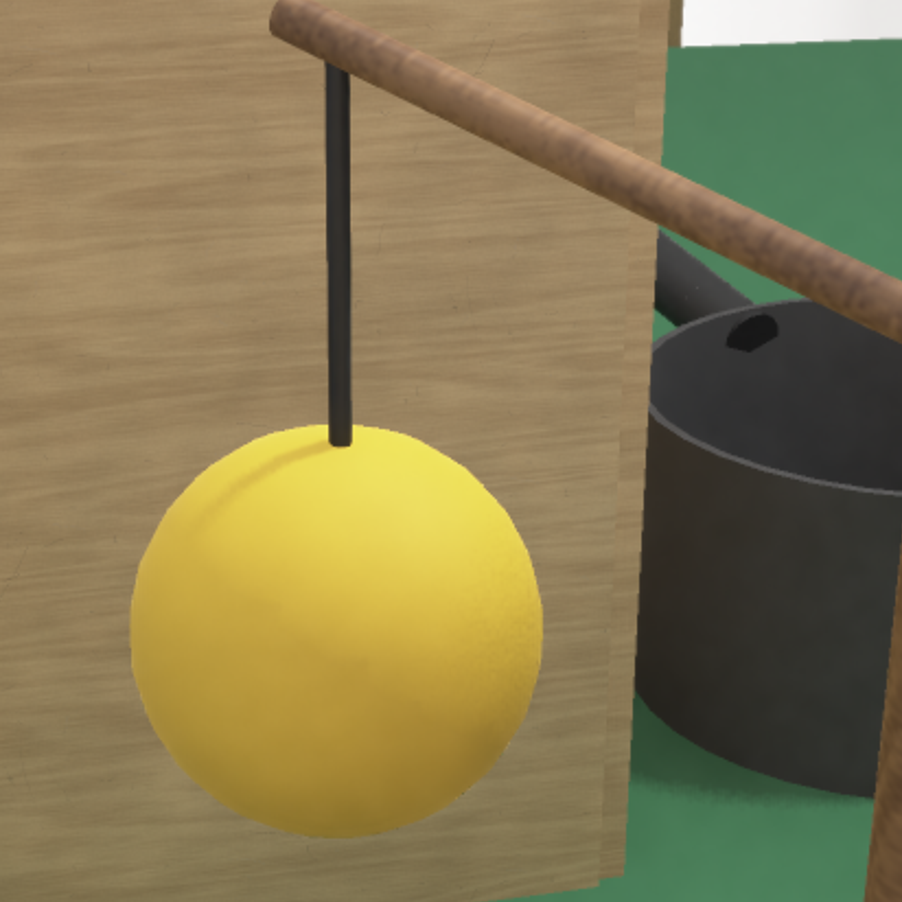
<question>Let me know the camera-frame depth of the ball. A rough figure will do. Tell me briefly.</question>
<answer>Around 30 centimeters.</answer>
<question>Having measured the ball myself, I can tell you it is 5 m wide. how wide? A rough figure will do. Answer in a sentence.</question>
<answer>Roughly 5 centimeters. The 5 m figure must have the wrong number or unit.</answer>
